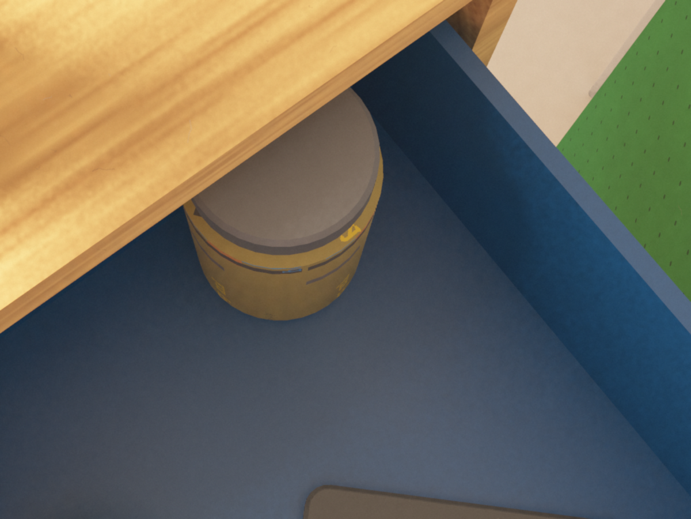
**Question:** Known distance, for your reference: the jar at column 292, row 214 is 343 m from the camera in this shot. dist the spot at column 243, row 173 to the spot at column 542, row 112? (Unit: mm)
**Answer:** about 1637 mm

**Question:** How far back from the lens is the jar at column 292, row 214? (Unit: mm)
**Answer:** Roughly 343 mm. The 343 m figure must have the wrong number or unit.

